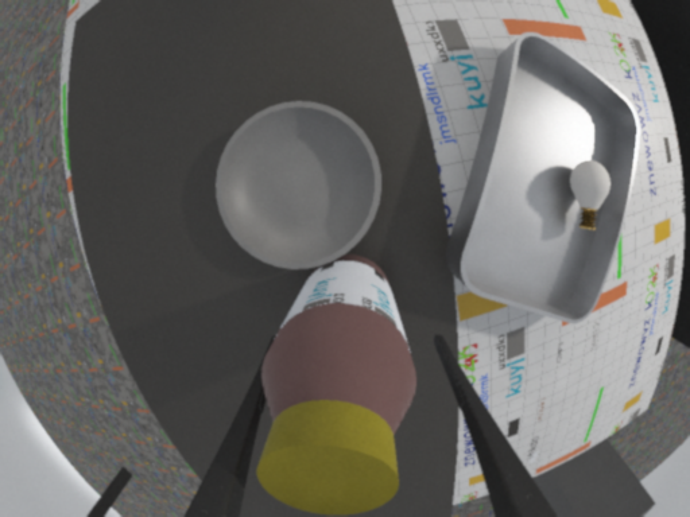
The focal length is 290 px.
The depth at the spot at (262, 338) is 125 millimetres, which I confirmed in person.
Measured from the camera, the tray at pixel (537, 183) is 101 millimetres away.
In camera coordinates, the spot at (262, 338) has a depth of 125 millimetres.
